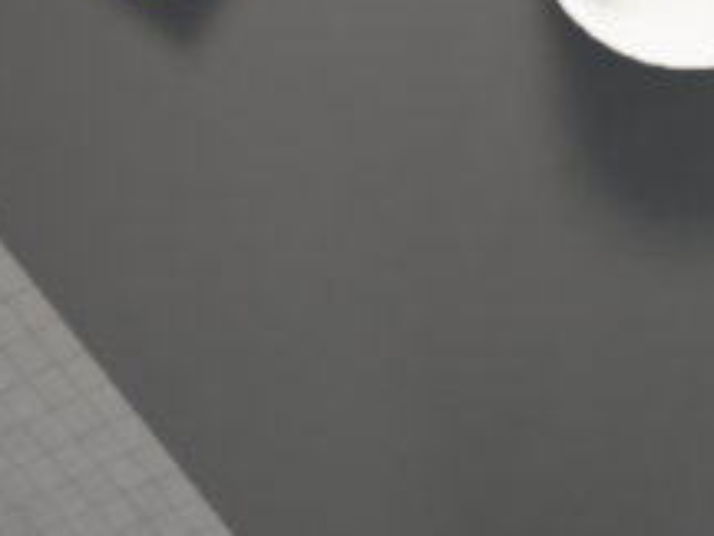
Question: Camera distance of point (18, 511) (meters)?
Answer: The distance from the camera to point (18, 511) is 1.426 m.

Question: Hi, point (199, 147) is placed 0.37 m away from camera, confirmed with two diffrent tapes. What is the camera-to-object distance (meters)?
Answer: The depth of point (199, 147) is 0.37 m.

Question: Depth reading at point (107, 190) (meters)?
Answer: The camera is separated from point (107, 190) by 0.385 m.

